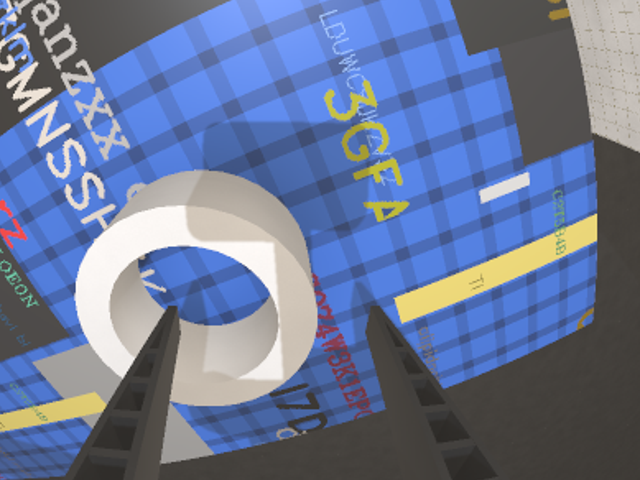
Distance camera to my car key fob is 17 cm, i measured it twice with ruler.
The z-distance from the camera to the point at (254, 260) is 16.1 cm.
